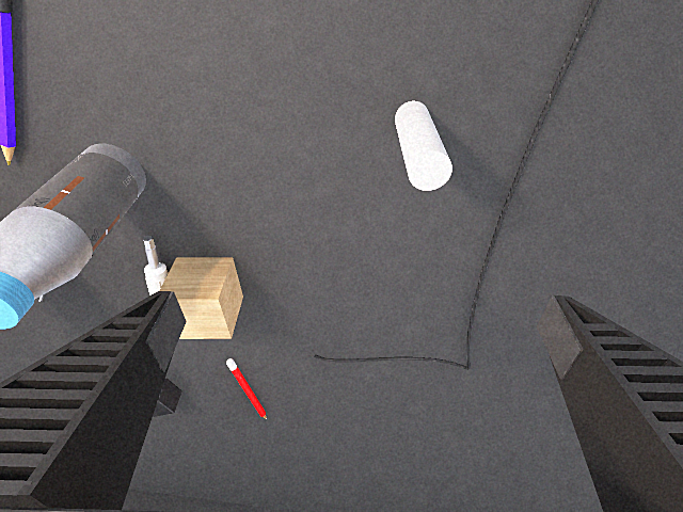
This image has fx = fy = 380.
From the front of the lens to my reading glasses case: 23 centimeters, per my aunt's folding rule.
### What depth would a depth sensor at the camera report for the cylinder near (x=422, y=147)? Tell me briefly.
I'd say 20 centimeters.

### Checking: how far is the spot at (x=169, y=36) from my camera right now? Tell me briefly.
About 23 centimeters from the camera.

